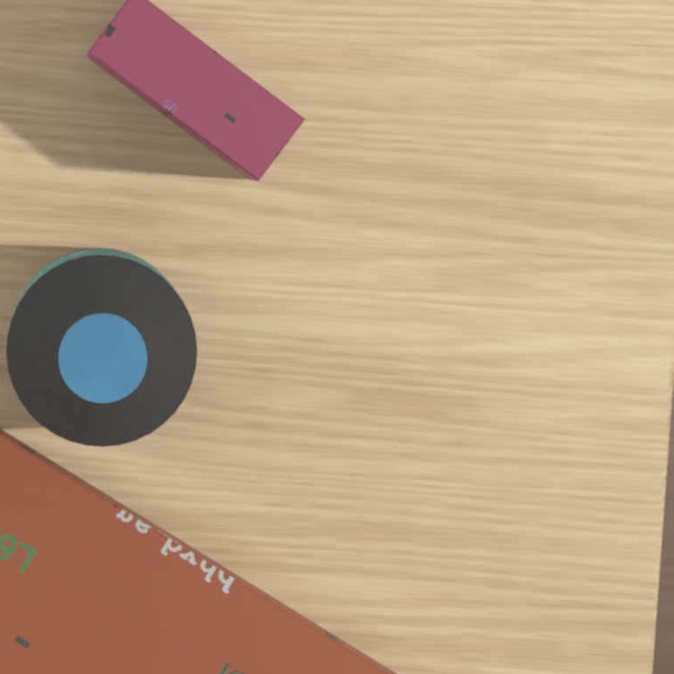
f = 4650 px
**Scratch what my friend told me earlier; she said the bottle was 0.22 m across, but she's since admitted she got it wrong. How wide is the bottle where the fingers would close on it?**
0.07 m.

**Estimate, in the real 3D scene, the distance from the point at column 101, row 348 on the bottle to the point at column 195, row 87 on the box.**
0.14 m.

